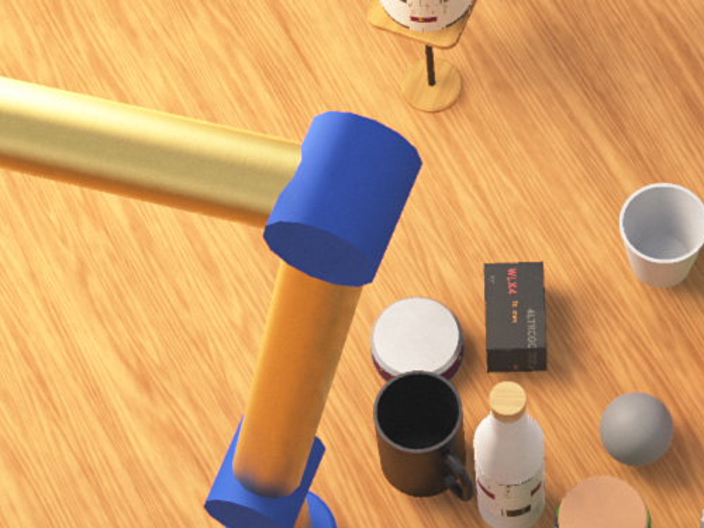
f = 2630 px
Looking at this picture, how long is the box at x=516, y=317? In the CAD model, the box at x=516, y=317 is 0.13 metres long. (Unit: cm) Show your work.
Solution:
Actual size = 13.0 cm (from the question)
There's nothing to calculate: the length is 13.0 cm.
